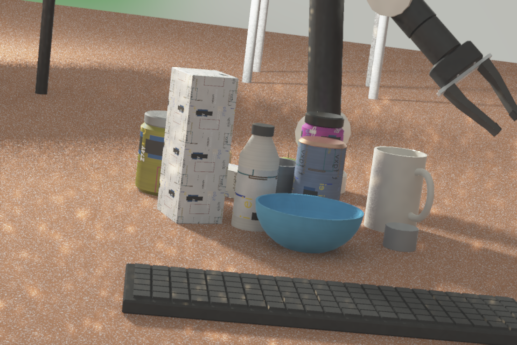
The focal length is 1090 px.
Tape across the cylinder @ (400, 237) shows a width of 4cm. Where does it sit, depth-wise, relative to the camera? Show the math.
Actual span ≈ 4.0 cm (given)
Edges: (384, 234), (416, 239)
Span in pixels = √((416 − 384)² + (239 − 234)²) = 32 px
Distance from the camera = focal length × actual span / span in pixels = 1090 × 4.0 / 32 = 136.2 cm
